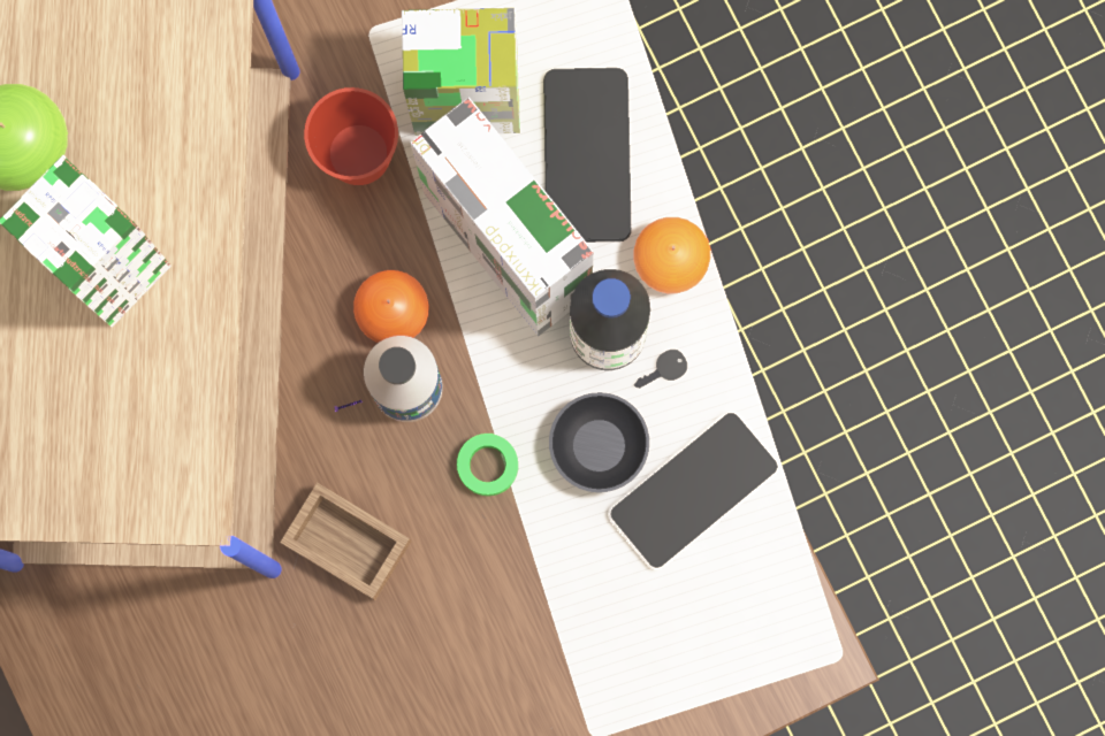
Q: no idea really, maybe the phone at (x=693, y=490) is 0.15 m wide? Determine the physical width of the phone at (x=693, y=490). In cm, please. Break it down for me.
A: Depth ~ 246.0 cm
Edges: (667, 459), (719, 521)
Size in the image = sqrt((719 - 667)**2 + (521 - 459)**2) = 81 px
Focal length ~ 2850 px
Actual size = depth * size in the image / focal length = 246.0 * 81 / 2850 = 7.0 cm
